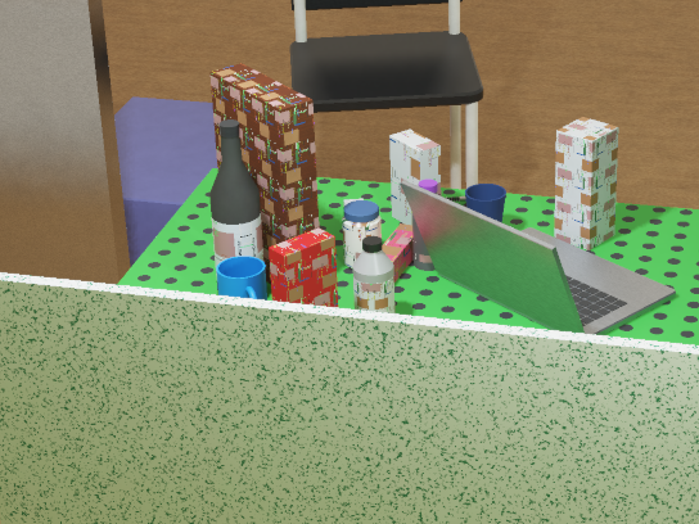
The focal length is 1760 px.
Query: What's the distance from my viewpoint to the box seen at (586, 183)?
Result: The box seen at (586, 183) sits 283 cm from the camera.
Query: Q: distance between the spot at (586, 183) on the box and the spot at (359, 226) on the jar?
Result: Measured point to point, the spot at (586, 183) on the box and the spot at (359, 226) on the jar are 37 cm apart.
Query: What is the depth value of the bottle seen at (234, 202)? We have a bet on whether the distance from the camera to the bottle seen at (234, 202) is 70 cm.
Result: In camera coordinates, the bottle seen at (234, 202) has a depth of 266 cm.
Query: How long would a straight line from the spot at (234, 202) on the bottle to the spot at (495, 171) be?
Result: The direct distance between the spot at (234, 202) on the bottle and the spot at (495, 171) works out to 214 cm.
